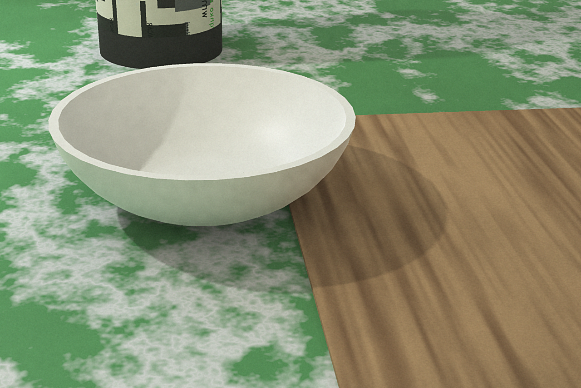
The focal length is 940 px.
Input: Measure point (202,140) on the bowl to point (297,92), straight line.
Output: 4 cm
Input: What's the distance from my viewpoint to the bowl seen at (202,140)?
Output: 34 cm
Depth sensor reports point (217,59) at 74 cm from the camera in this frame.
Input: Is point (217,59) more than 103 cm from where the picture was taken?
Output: nope
